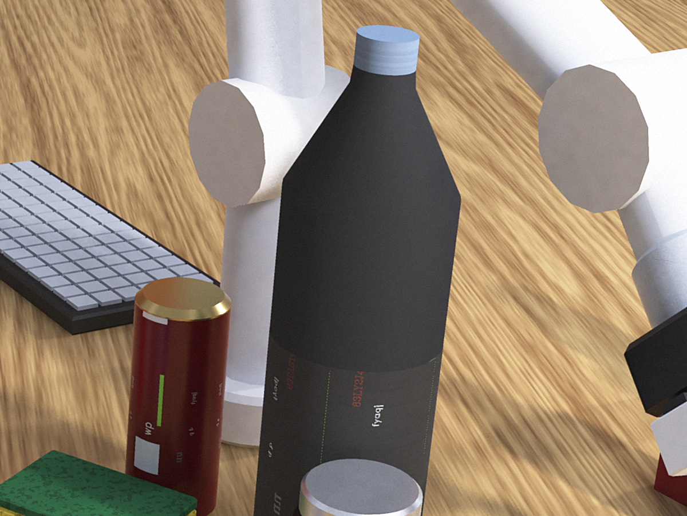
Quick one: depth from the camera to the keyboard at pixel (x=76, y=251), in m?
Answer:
1.36
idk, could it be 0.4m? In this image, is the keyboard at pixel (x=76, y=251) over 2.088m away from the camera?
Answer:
No.
